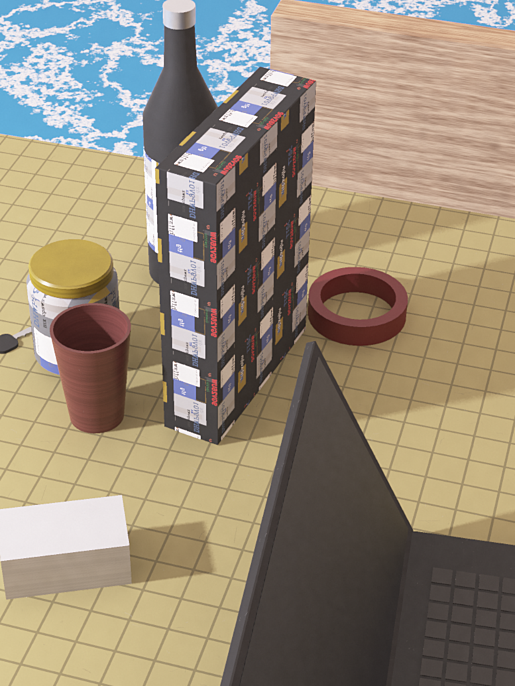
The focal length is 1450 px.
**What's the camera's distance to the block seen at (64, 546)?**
1159 millimetres

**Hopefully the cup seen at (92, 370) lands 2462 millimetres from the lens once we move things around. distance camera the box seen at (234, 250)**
1218 millimetres

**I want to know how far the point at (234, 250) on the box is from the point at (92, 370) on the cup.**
169 millimetres

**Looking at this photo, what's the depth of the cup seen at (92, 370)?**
1271 millimetres

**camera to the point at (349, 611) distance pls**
1054 millimetres

